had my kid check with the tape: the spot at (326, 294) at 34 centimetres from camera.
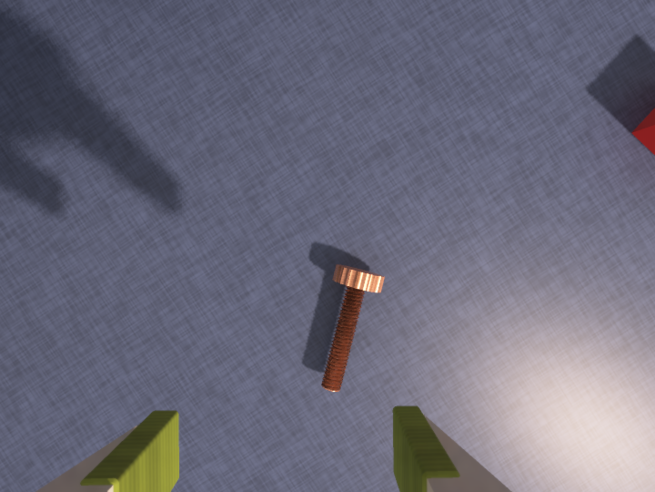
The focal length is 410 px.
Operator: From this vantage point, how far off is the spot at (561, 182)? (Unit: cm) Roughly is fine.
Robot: Depth: 34 centimetres.
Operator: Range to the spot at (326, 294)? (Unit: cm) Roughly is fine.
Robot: That's given as 34 centimetres.
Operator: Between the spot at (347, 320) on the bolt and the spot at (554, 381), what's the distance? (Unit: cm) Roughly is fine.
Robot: Straight line: 18 centimetres.
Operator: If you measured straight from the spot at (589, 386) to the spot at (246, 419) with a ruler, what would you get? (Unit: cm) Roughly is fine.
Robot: 29 centimetres
